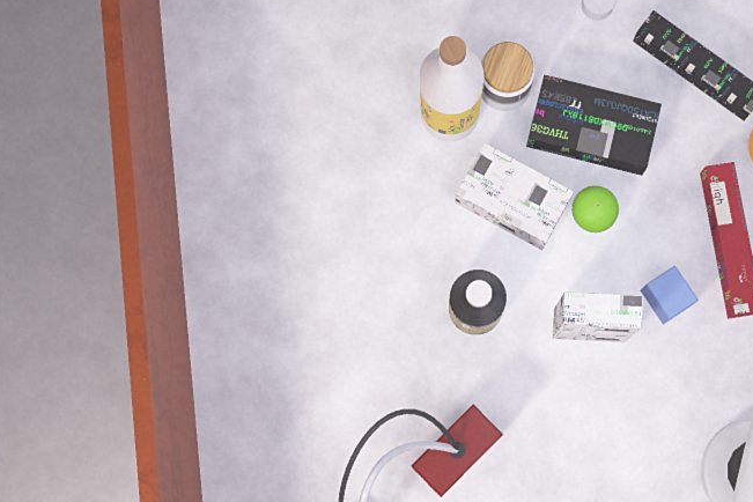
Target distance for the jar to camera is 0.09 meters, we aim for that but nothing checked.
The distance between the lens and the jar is 1.98 meters.
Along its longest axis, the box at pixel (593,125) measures 0.15 meters.
